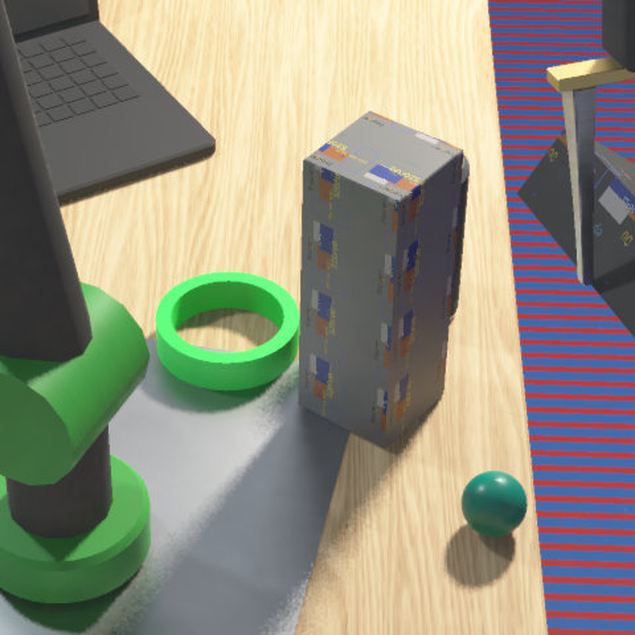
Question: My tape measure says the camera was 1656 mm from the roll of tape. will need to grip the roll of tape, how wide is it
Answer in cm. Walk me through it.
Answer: Depth = 165.6 cm (from the question)
Opposite edges: (156, 330), (298, 330)
Span in the image = 298 − 156 = 142 px
Focal length ≈ 1990 px
True span = depth × span in the image ÷ focal length = 165.6 × 142 ÷ 1990 = 11.8 cm
